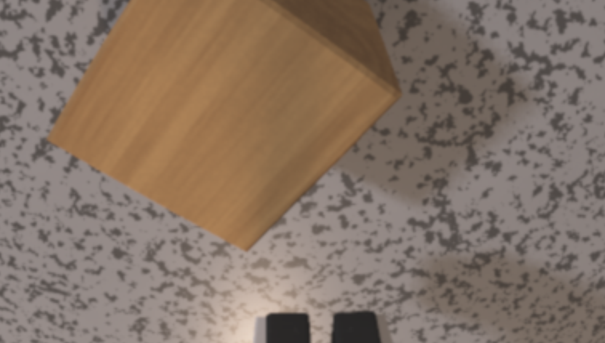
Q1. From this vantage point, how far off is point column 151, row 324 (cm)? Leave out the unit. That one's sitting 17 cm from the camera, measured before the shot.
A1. 17

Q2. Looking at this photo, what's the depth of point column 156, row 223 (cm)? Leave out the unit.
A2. 14.6

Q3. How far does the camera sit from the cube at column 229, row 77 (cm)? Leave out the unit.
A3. 8

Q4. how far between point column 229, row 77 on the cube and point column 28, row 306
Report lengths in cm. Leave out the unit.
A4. 12.5

